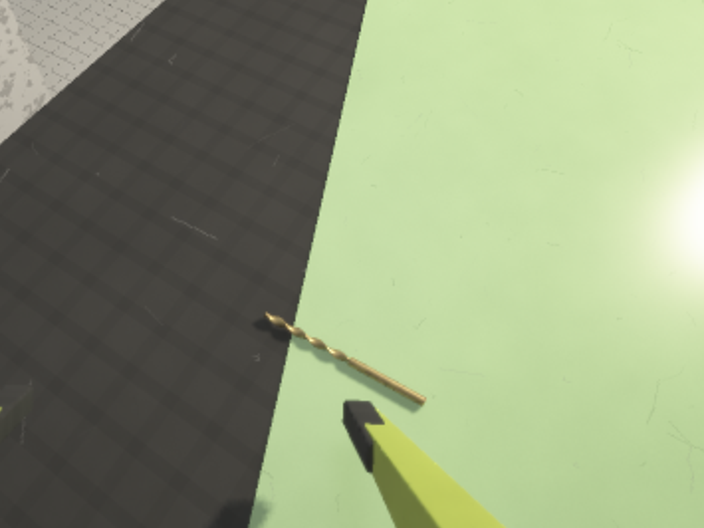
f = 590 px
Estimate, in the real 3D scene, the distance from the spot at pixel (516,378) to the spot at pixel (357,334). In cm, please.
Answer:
5.3 centimetres
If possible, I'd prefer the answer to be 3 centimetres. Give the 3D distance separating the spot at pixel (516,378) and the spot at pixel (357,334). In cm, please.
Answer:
5.3 centimetres
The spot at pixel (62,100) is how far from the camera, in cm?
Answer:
25.1 centimetres
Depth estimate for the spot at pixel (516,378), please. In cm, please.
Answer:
21.3 centimetres
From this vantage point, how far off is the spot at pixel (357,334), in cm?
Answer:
21.4 centimetres
